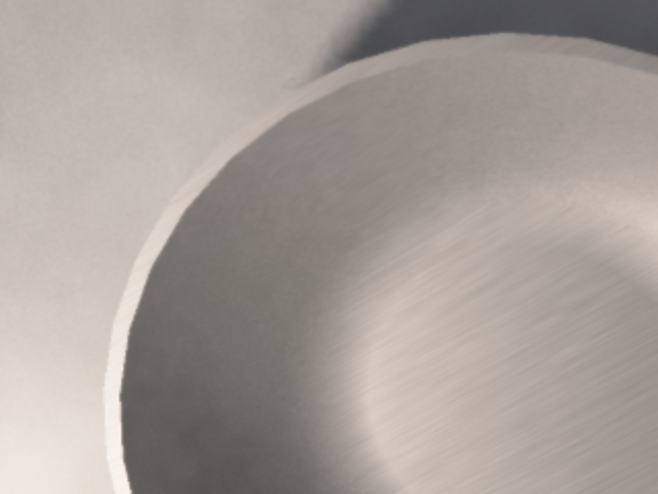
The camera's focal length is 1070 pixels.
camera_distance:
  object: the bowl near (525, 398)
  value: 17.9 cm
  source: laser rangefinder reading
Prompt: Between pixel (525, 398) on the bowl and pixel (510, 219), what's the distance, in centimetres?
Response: Approximately 3.2 cm.

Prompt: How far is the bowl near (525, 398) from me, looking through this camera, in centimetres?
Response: 17.9 cm.

